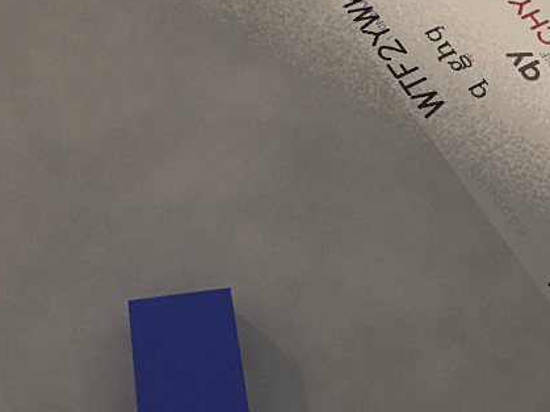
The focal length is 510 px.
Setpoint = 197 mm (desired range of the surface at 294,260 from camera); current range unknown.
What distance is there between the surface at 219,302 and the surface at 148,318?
Roughly 27 mm
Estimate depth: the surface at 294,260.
Roughly 232 mm
